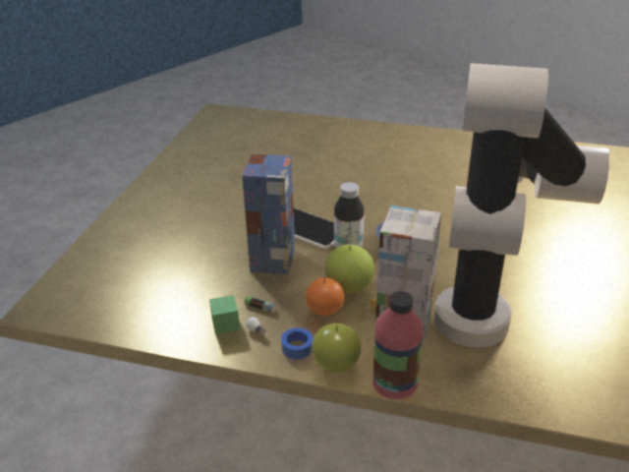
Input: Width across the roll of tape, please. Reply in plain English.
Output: That'd be about 0.045 meters.
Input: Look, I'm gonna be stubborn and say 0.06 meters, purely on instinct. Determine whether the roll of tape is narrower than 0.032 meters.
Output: Nope.
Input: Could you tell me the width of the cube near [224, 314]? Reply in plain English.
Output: Roughly 0.039 meters.
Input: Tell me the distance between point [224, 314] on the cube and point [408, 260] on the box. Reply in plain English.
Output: I'd say 0.293 meters.
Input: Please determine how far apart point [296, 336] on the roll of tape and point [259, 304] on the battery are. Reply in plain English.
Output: Close to 0.092 meters.
